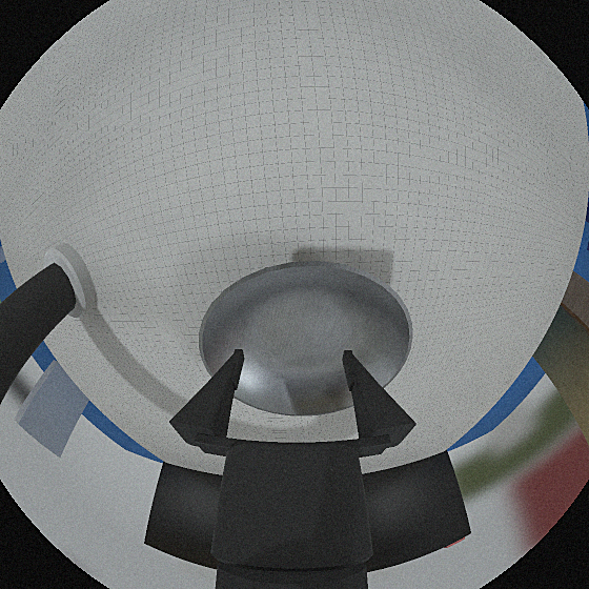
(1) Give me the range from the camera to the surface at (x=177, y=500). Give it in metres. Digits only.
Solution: 0.422
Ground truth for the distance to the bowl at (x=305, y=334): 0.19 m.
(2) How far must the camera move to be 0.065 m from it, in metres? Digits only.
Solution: 0.125
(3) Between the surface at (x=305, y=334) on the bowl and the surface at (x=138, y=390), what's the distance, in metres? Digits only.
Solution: 0.302
